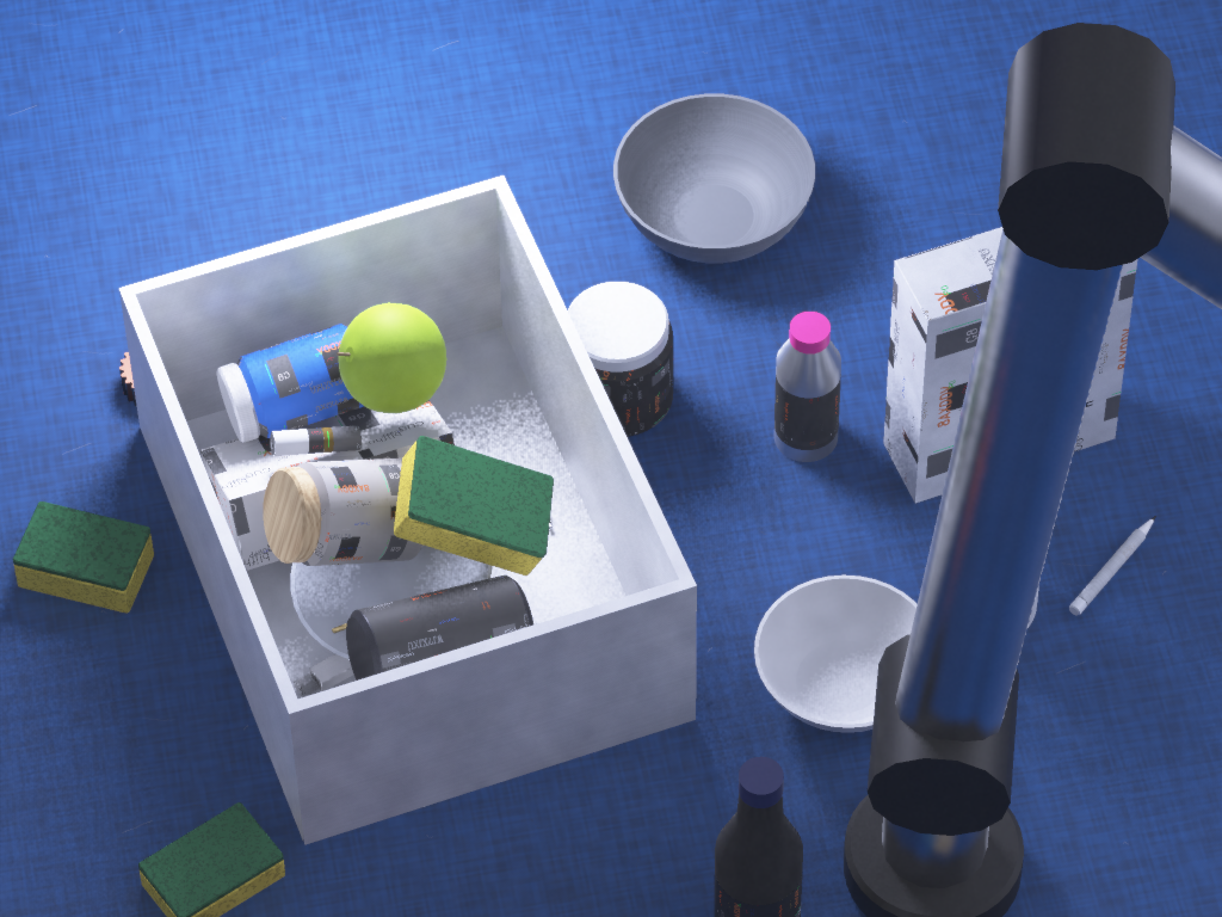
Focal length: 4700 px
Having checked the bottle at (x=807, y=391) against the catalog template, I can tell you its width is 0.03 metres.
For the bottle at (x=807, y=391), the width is 0.03 metres.
